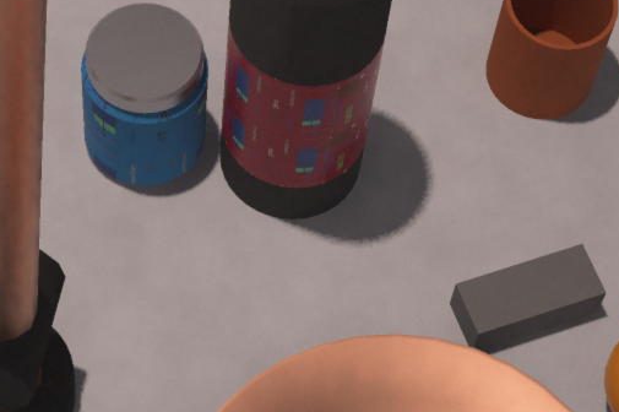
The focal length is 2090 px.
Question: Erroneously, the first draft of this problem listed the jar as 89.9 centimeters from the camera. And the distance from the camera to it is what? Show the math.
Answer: Real size ≈ 11.4 cm
Edges: (144, 3), (144, 184)
Apparent size = 184 − 3 = 181 px
Depth = focal length × real size / apparent size = 2090 × 11.4 / 181 = 131.6 cm
